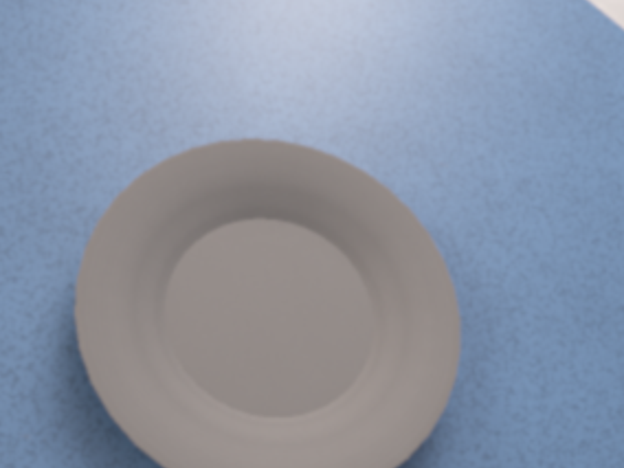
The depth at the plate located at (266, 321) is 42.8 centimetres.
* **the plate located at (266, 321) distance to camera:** 42.8 centimetres
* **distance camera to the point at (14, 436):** 38.1 centimetres
